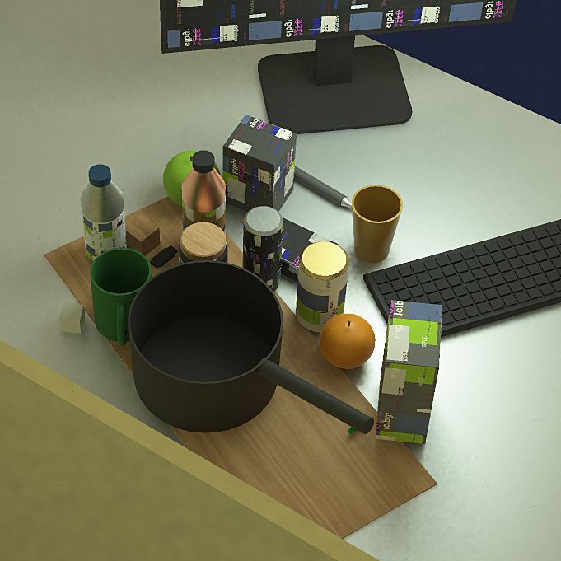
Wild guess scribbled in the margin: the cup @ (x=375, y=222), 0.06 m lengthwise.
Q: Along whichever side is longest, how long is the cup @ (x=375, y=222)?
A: 0.11 m
